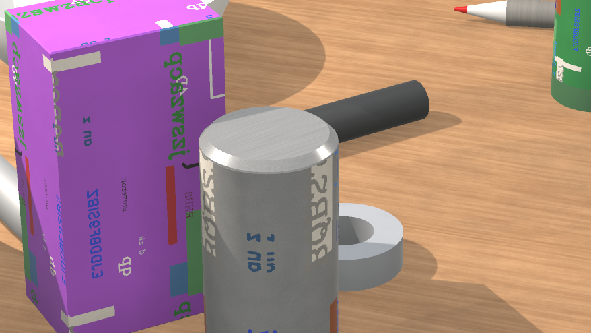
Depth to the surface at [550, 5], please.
1.37m.
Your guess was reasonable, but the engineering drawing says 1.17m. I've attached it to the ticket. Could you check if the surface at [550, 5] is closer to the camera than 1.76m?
Yes.
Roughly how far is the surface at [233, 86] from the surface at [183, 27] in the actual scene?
0.28m.
